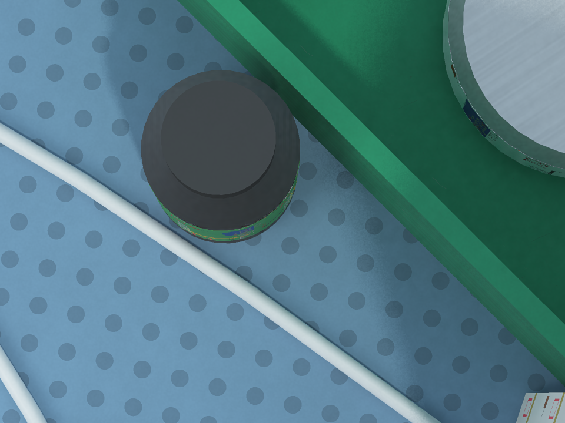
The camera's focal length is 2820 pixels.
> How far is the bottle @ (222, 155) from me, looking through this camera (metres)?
0.73m
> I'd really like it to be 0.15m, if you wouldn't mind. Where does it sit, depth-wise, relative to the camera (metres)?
0.73m
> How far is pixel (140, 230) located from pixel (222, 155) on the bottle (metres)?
0.11m
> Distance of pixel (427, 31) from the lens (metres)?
0.84m
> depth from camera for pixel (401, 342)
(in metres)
0.84m
